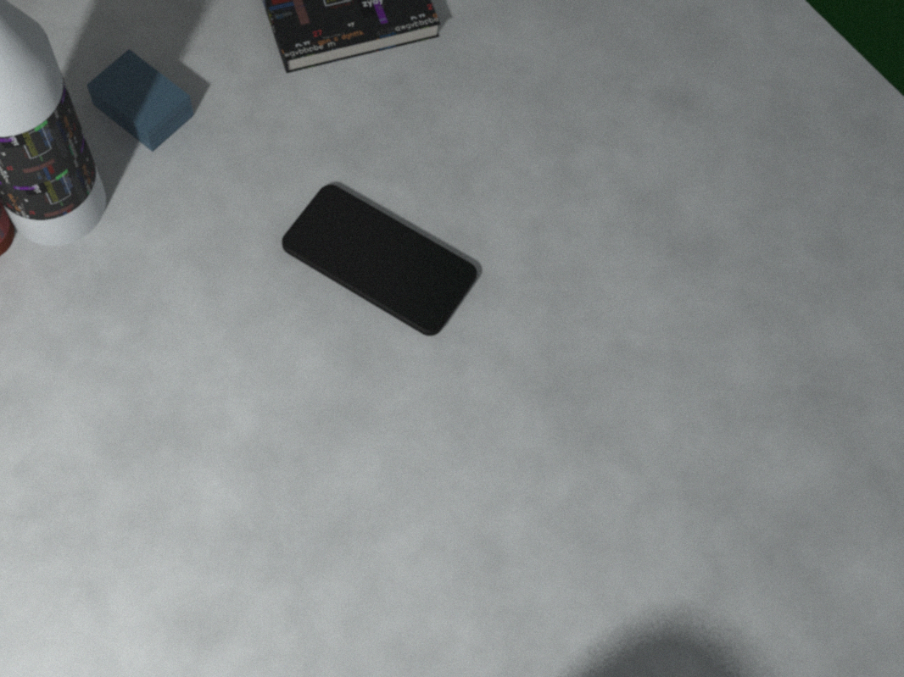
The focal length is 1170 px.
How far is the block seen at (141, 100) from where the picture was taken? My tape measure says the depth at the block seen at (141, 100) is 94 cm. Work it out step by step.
Distance = 94.0 cm (given)
So the depth is 94.0 cm.
